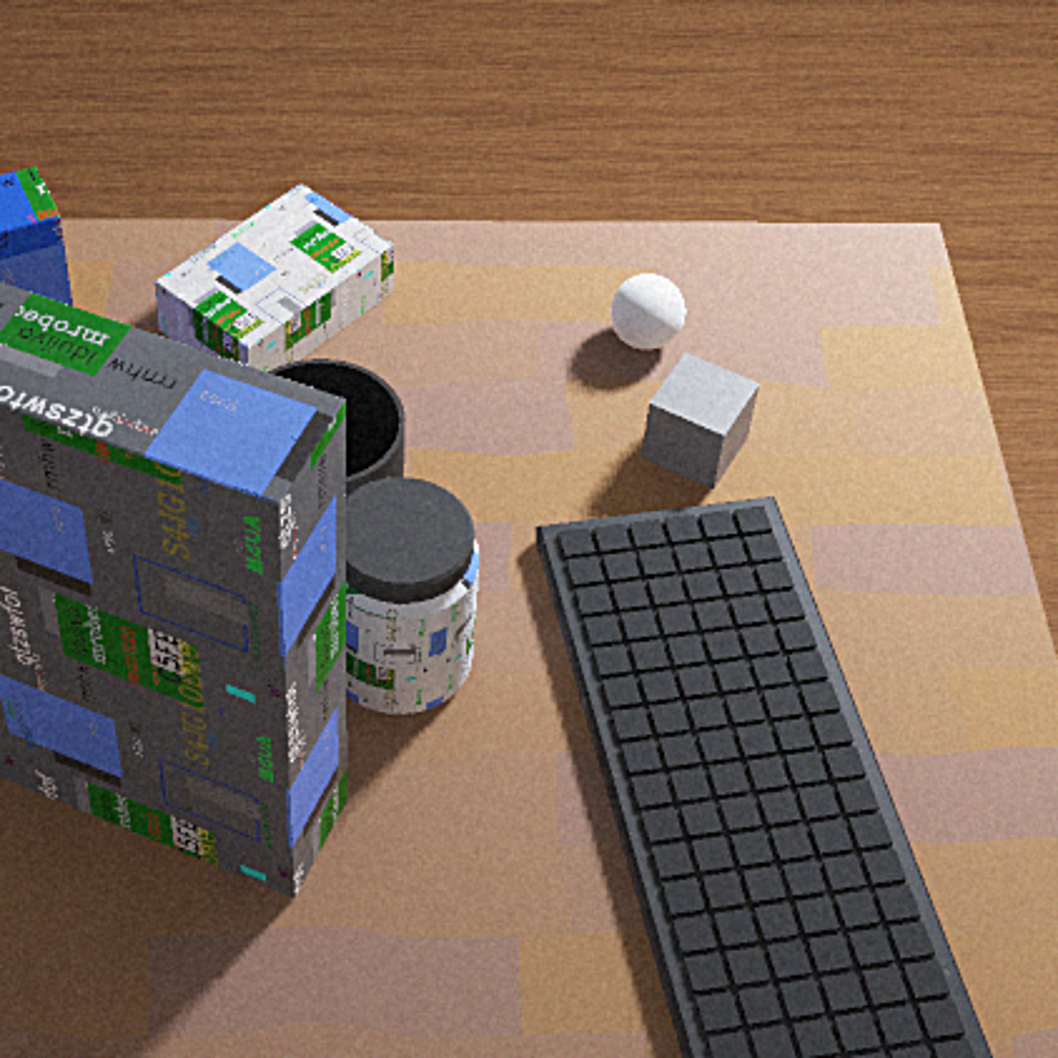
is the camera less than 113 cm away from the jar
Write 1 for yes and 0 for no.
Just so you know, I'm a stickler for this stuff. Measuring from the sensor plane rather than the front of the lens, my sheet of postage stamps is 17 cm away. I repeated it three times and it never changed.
1
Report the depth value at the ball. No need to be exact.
116 cm
